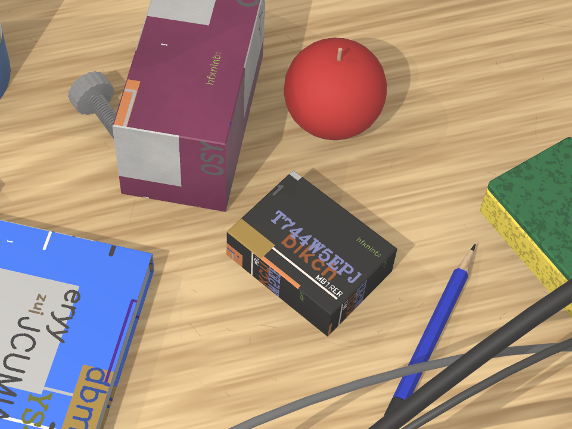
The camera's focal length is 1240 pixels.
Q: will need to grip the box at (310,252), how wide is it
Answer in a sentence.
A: The box at (310,252) measures 9 cm across.
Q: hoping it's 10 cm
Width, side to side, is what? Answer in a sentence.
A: In reality, the box at (310,252) is 9 cm wide.
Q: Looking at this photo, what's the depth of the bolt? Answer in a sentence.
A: In camera coordinates, the bolt has a depth of 82 cm.
